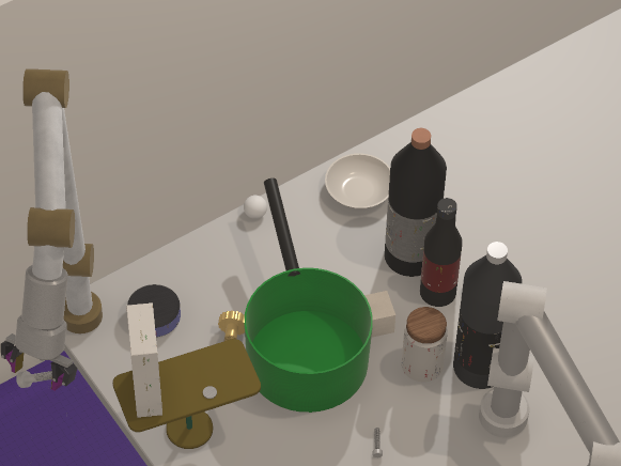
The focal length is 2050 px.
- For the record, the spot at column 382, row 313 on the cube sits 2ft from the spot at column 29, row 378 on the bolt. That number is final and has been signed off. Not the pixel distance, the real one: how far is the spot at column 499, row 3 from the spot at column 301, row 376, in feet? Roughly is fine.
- 4ft
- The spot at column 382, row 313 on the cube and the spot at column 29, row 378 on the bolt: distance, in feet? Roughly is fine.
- 2ft
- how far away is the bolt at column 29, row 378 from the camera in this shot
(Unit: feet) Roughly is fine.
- 9ft
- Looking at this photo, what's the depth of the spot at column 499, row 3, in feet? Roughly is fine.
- 12ft
